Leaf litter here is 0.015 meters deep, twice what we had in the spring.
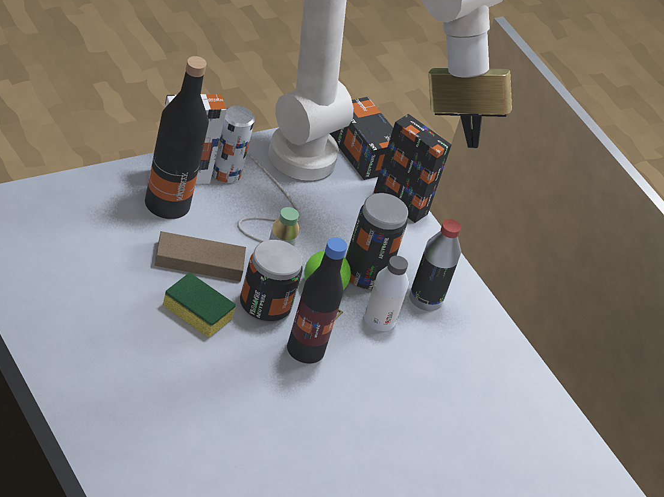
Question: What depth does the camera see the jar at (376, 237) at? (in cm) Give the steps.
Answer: True size ≈ 16.3 cm
Endpoints: (360, 287), (391, 194)
Size in pixels = sqrt((391 - 360)^2 + (287 - 194)^2) = 98 px
Focal length ≈ 1890 px
Distance = focal length * true size / size in pixels = 1890 * 16.3 / 98 = 314.4 cm
